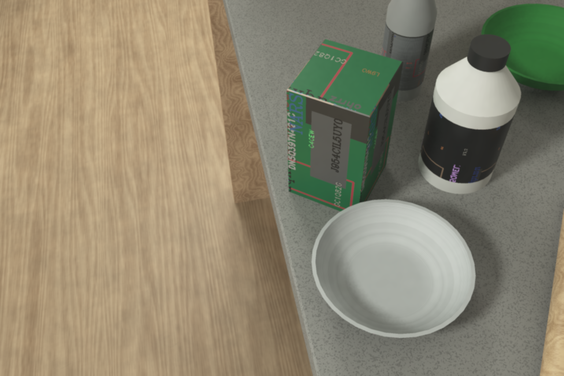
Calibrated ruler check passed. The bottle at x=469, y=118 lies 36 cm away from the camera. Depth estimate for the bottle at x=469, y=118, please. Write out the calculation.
Distance = 36.0 cm (from the question)
There's nothing to calculate: the depth is 36.0 cm.
